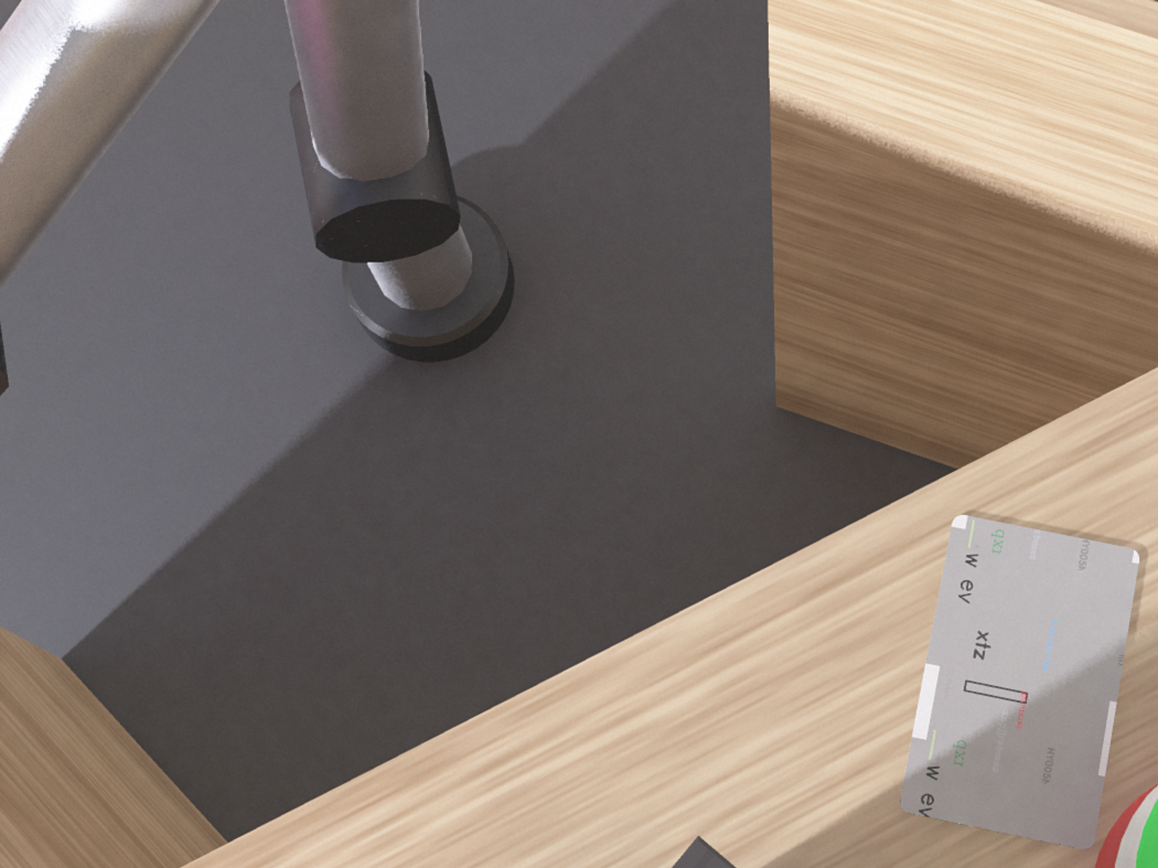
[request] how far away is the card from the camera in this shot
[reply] 21.9 inches
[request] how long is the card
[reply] 3.4 inches
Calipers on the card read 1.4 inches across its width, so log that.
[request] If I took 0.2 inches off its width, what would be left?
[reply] 1.2 inches
